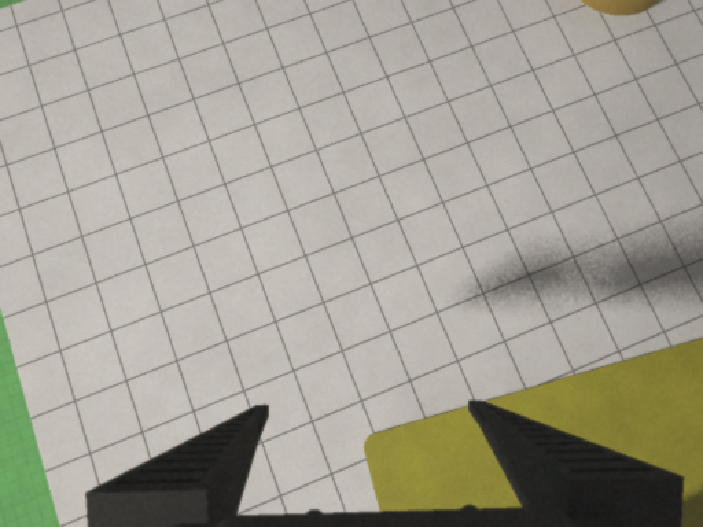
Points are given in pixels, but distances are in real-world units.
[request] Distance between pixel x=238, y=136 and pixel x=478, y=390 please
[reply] Approximately 0.254 meters.
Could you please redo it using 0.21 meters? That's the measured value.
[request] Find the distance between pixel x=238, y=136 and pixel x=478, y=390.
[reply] 0.21 meters.
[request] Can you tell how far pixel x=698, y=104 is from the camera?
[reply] Approximately 0.258 meters.
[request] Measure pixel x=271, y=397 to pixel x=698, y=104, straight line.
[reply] Approximately 0.323 meters.
